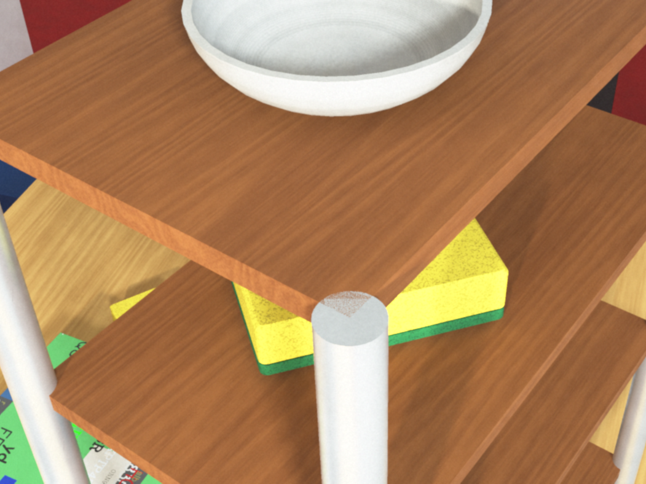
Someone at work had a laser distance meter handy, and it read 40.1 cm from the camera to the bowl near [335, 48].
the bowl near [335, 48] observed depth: 40.1 cm
